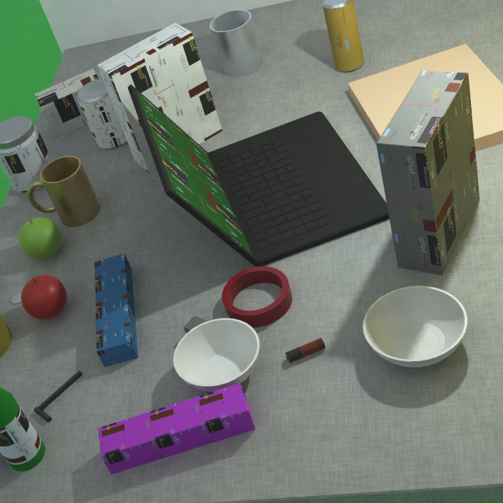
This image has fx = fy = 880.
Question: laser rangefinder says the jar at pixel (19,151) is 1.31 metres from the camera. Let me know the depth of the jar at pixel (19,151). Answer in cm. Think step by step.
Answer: Depth = 131.0 cm (given)
Answer: 131.0 cm
